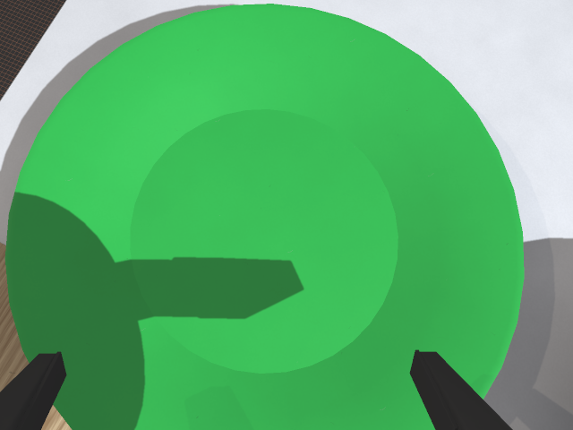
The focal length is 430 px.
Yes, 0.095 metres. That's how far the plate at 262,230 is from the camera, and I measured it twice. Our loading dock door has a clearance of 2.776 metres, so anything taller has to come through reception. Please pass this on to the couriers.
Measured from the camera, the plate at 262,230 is 0.095 metres away.
